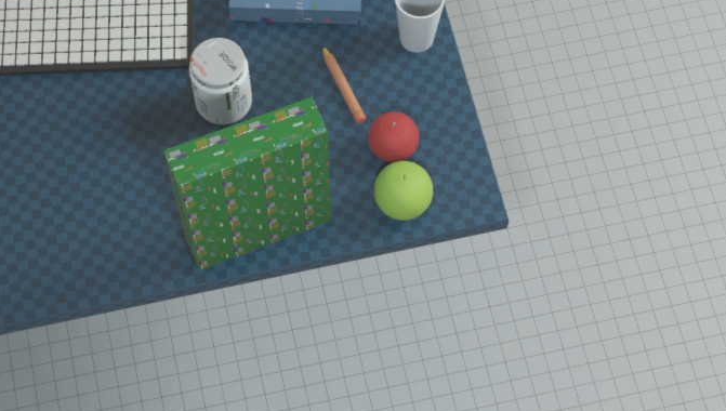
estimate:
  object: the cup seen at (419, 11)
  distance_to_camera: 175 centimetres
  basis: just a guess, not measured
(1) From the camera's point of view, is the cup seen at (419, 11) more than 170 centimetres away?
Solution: yes
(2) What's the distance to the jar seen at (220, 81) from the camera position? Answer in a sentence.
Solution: Relative to the camera, the jar seen at (220, 81) sits at a depth of 202 centimetres.
